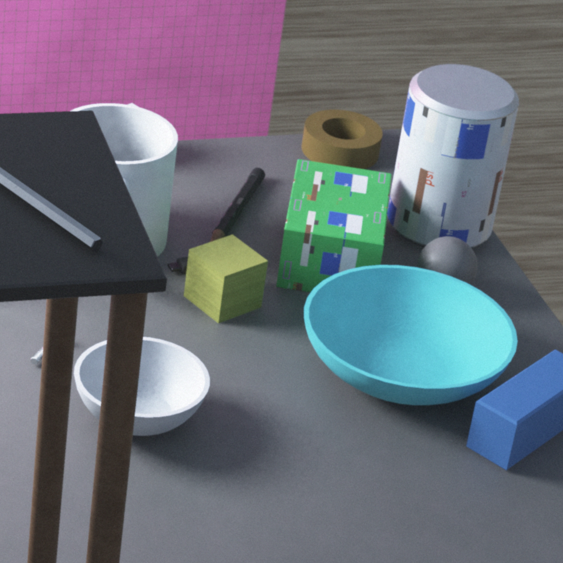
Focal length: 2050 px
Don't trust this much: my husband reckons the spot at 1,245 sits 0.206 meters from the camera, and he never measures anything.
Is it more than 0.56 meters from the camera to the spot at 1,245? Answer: Yes.
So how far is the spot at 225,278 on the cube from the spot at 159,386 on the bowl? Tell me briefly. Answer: About 0.094 meters, straight-line.
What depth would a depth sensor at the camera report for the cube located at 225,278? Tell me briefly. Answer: 1.286 meters.
